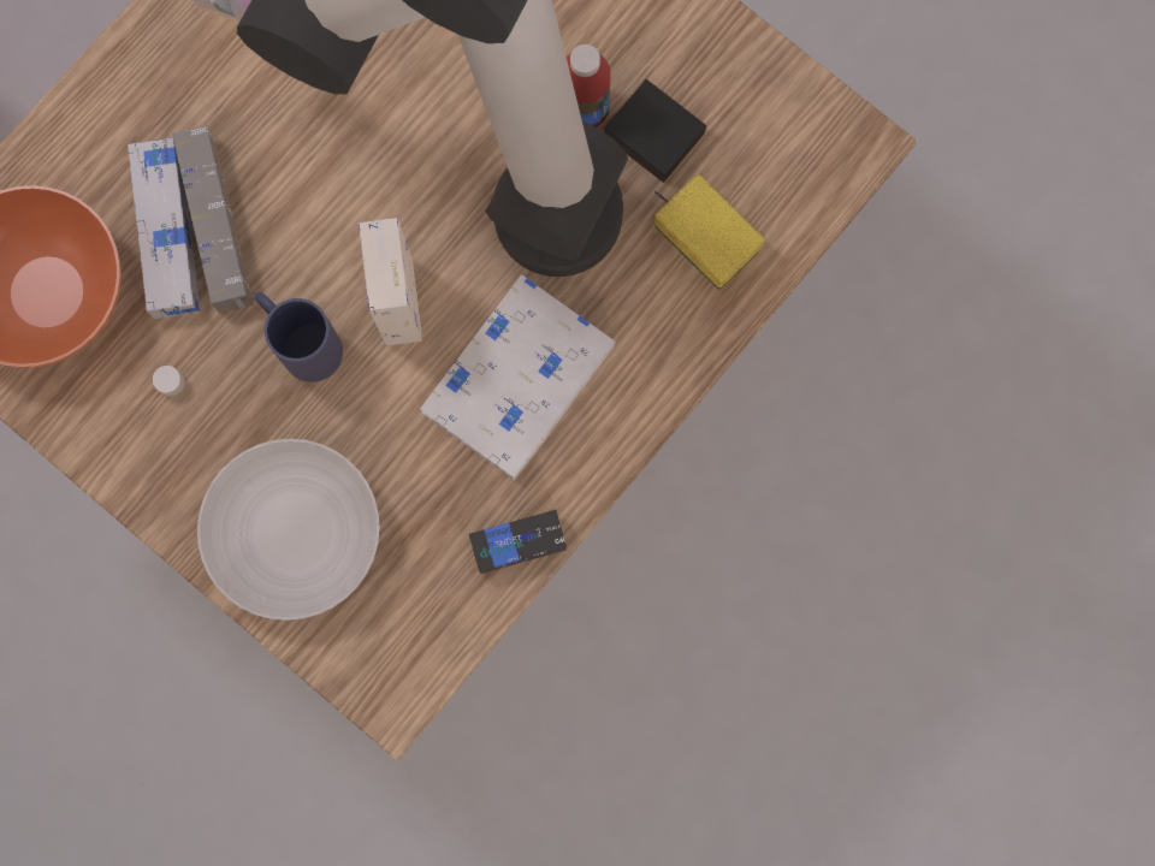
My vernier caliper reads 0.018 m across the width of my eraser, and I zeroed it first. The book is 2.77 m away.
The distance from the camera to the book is 2.77 m.
